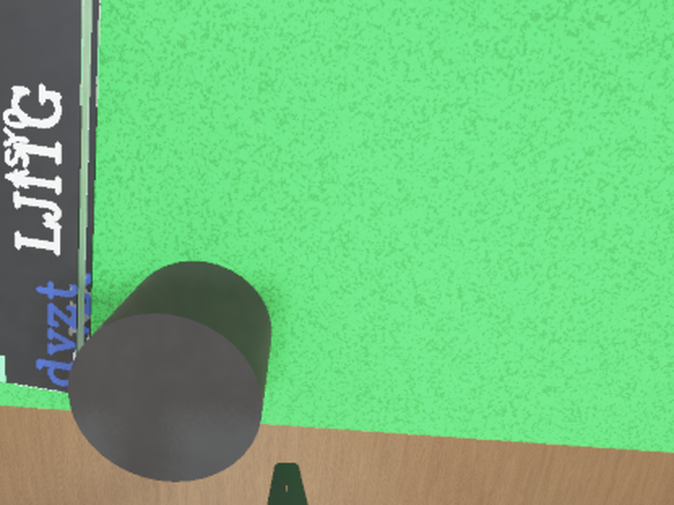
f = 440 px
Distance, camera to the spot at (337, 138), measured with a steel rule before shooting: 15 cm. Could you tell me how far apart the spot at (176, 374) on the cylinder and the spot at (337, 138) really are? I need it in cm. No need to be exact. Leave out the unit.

9

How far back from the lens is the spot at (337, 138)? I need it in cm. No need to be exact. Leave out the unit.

15

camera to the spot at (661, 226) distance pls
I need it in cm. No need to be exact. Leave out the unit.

17

